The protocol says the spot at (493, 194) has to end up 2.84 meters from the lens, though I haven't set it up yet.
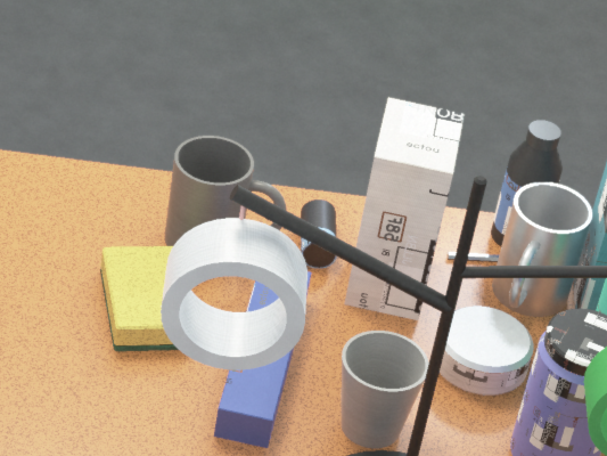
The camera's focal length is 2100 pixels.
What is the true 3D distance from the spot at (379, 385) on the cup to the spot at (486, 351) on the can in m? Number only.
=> 0.1
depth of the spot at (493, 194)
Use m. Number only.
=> 3.41
